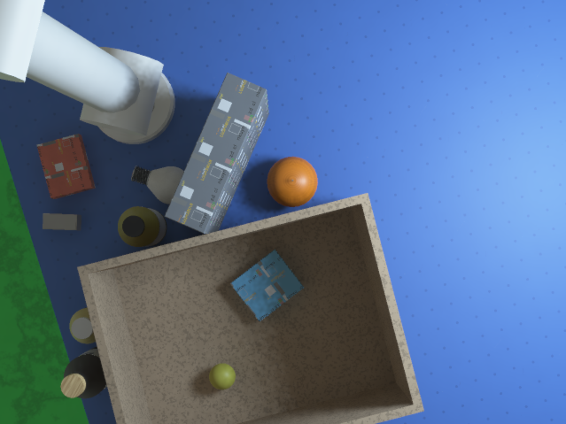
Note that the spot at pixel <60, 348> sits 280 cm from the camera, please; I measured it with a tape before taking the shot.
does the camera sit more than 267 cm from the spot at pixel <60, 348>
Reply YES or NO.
YES
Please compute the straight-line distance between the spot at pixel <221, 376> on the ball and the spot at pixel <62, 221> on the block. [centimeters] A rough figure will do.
36 cm
